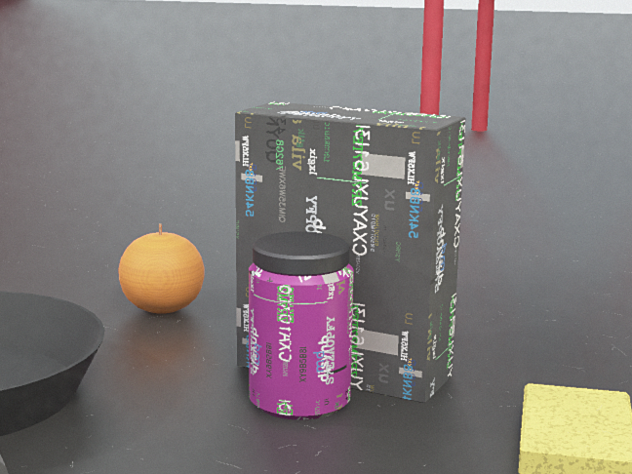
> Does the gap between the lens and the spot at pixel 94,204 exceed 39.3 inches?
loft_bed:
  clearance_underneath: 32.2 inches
Yes
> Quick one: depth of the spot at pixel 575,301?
43.6 inches
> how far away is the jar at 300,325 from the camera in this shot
31.7 inches
